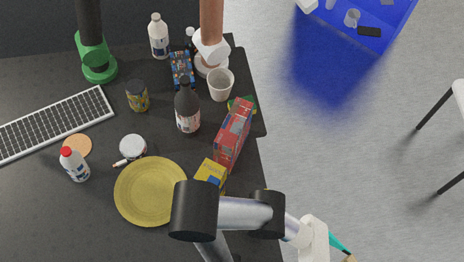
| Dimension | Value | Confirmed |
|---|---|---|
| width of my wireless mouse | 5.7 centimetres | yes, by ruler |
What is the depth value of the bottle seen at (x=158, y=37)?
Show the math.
True span ≈ 6.2 cm
Edge pixels: (149, 37), (168, 34)
Apparent span = √((168 - 149)² + (37 - 34)²) = 19 px
Focal length ≈ 470 px
Distance from the camera = focal length · true span / apparent span = 470 · 6.2 / 19 = 153.4 cm
